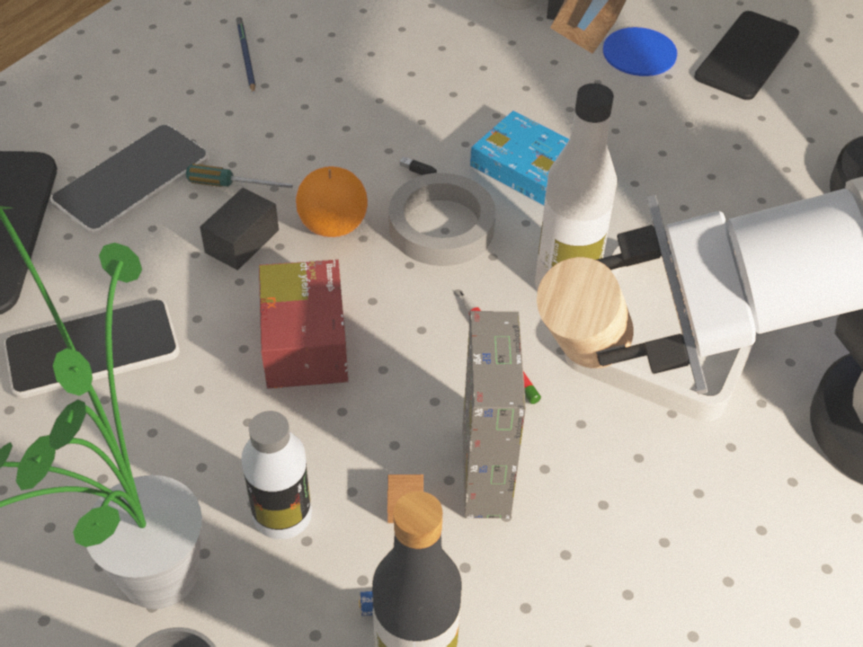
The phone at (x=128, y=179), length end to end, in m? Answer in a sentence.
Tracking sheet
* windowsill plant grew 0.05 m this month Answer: I'd put the phone at (x=128, y=179) at 0.16 m.
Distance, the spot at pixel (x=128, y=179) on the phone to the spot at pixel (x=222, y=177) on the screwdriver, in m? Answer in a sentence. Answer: The distance is about 0.1 m.
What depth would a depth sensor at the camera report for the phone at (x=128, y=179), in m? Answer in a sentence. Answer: The depth is 1.22 m.
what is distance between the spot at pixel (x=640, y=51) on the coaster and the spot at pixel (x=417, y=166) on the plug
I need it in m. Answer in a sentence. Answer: My estimate is 0.33 m.
